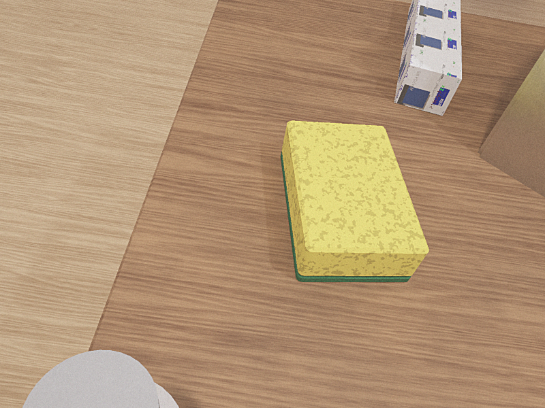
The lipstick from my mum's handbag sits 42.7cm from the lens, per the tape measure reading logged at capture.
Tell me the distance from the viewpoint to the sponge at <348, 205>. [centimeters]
26 cm.
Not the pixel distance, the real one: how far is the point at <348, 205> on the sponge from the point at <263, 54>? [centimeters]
21.4 cm.
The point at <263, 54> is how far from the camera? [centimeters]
41.5 cm.
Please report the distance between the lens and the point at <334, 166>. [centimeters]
28 cm.
